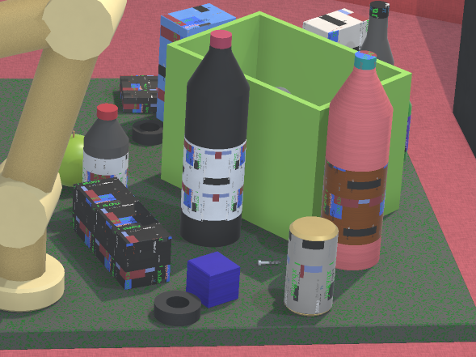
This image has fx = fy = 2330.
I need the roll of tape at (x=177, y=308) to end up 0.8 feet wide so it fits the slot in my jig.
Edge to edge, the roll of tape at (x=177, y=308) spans 0.2 feet.
